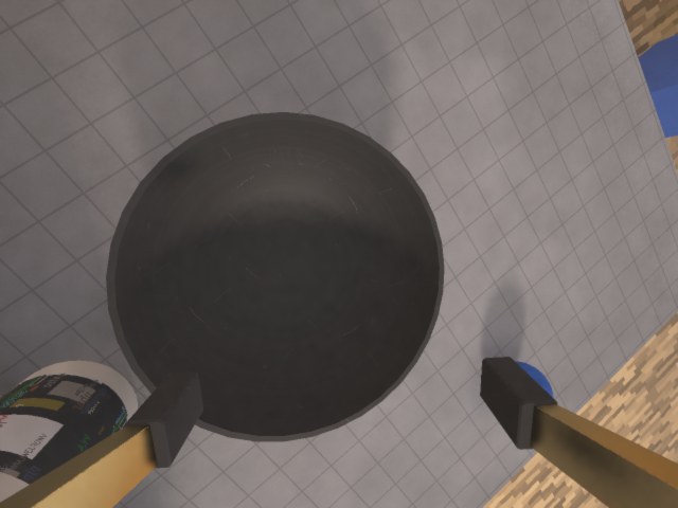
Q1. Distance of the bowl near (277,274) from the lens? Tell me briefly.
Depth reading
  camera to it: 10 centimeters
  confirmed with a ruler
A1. 10 centimeters from the camera.

